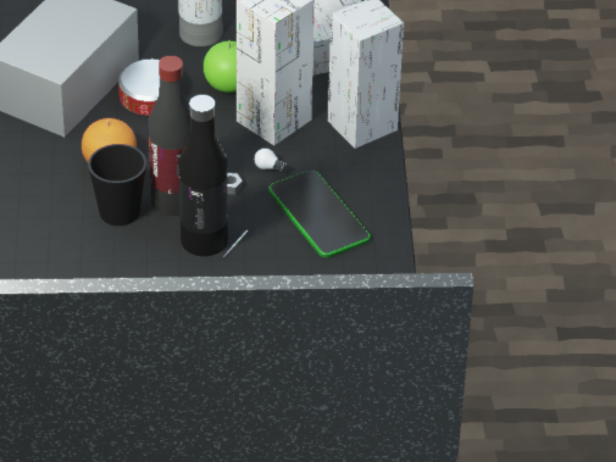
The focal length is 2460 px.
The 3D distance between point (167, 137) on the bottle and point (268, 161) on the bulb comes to 0.6 ft.
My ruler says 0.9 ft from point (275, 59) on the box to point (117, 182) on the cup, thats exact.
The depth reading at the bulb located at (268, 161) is 10.9 ft.
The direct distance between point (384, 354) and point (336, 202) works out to 2.1 ft.
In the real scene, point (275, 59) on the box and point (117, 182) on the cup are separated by 0.9 ft, point to point.
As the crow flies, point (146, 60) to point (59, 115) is 0.5 ft.
